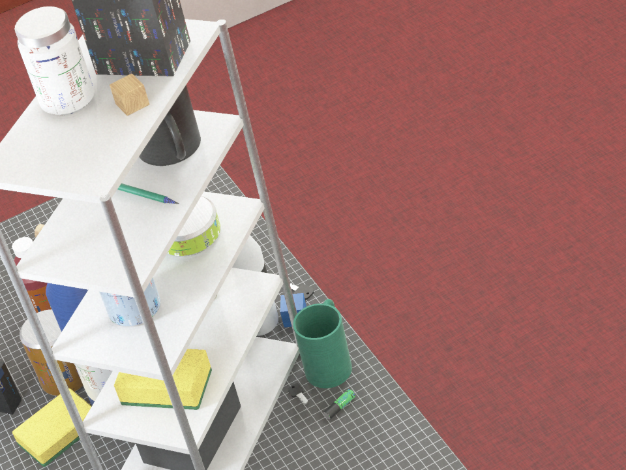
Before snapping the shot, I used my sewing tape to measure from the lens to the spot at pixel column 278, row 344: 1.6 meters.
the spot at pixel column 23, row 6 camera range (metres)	3.2
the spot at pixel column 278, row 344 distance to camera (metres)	1.6
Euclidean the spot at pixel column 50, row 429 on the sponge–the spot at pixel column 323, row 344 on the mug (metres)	0.3
